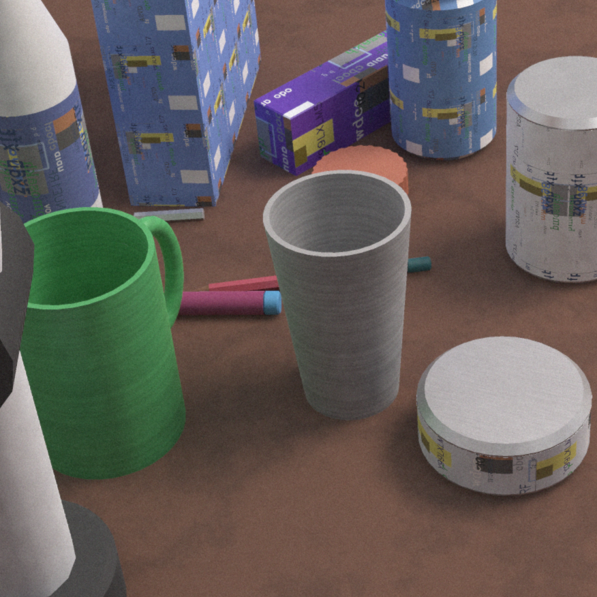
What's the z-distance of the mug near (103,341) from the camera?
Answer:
656 mm
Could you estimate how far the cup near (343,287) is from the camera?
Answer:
661 mm
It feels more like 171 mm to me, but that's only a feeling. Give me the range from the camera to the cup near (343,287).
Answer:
661 mm
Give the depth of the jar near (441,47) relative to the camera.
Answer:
848 mm
